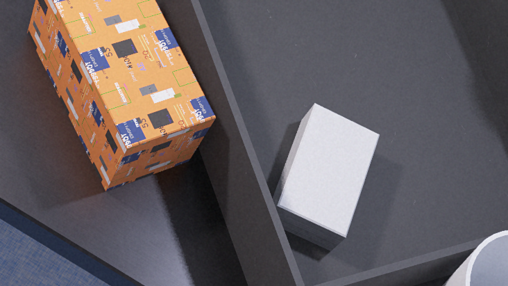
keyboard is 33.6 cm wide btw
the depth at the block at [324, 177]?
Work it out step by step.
Actual size ≈ 5.6 cm
Endpoints: (285, 163), (360, 191)
Size in the image = sqrt((360 - 285)^2 + (191 - 163)^2) = 80 px
Focal length ≈ 1130 px
Distance from the camera = focal length * actual size / size in the image = 1130 * 5.6 / 80 = 79.1 cm
